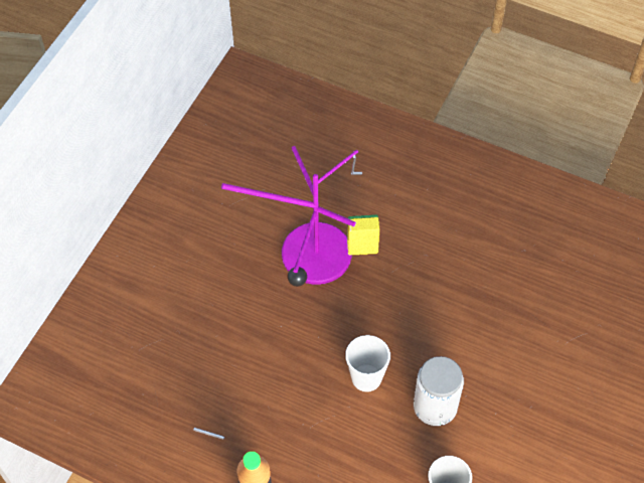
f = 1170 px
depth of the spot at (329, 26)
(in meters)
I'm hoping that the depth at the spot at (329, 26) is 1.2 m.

3.68

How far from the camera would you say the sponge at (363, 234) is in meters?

2.36

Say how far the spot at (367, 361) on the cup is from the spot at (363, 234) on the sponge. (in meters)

0.26

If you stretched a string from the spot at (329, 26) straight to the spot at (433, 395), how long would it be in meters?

1.78

